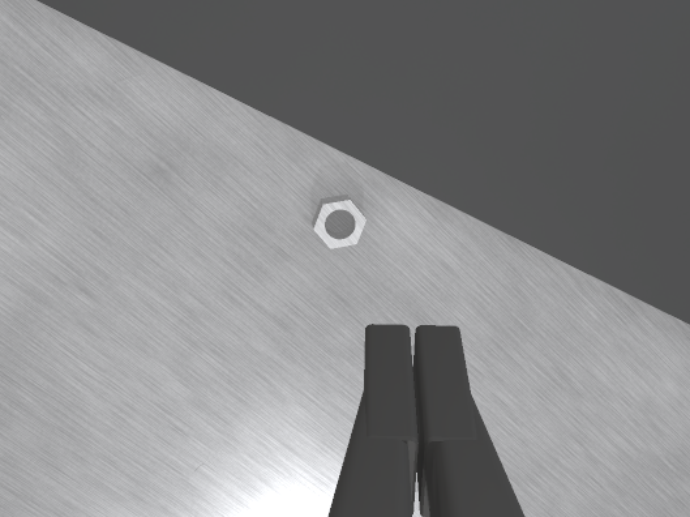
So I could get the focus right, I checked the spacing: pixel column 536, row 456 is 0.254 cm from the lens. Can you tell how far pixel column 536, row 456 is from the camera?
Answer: That 0.254 cm doesn't fit this picture. I'd estimate 0.254 m.
